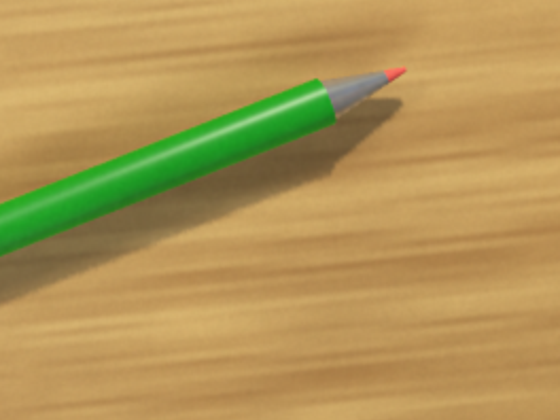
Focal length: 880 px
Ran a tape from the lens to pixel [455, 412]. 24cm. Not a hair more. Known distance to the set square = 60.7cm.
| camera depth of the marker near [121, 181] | 20.1cm. |
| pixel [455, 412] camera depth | 24cm. |
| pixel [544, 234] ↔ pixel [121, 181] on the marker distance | 10.8cm. |
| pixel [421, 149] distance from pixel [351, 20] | 3.7cm. |
